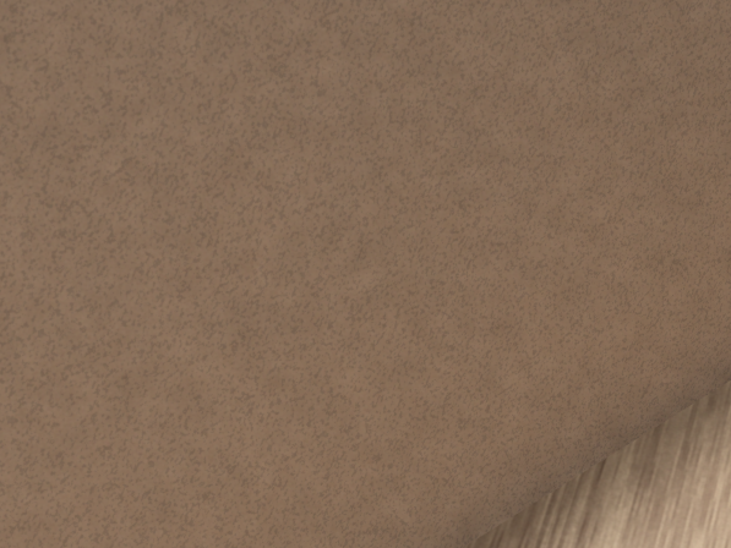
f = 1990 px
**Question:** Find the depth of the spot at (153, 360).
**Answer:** 0.331 m

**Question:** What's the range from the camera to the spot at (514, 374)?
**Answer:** 0.407 m

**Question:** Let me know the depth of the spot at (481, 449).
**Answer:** 0.409 m

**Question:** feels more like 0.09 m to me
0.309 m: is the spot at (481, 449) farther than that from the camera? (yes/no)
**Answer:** yes

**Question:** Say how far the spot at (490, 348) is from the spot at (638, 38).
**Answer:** 0.068 m

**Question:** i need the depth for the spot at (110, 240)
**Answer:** 0.313 m

